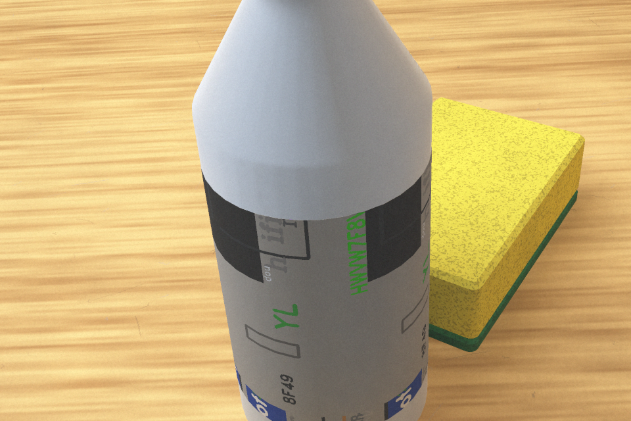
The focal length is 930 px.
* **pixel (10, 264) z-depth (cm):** 39
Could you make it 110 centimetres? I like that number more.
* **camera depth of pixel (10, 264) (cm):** 39
